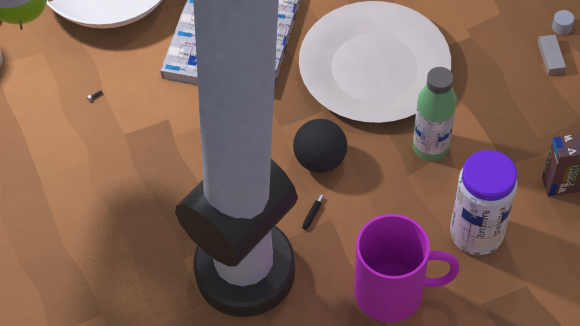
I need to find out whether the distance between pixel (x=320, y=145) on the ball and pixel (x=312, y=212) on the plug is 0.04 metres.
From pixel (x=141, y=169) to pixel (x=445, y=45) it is 0.43 metres.
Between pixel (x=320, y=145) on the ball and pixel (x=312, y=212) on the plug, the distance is 0.08 metres.
